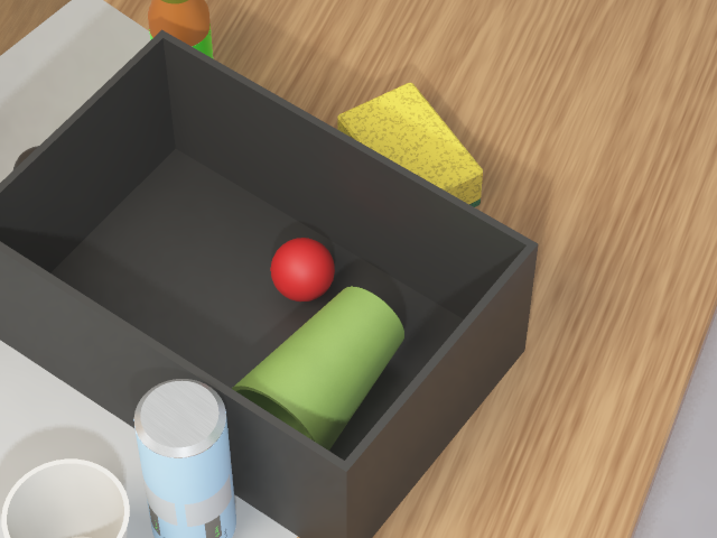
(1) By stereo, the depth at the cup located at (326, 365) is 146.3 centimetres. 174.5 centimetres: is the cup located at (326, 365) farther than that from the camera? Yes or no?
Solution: no
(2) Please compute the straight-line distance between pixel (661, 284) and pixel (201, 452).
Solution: 44.8 centimetres
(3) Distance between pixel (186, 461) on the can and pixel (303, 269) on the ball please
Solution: 25.6 centimetres
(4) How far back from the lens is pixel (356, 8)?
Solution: 177.6 centimetres
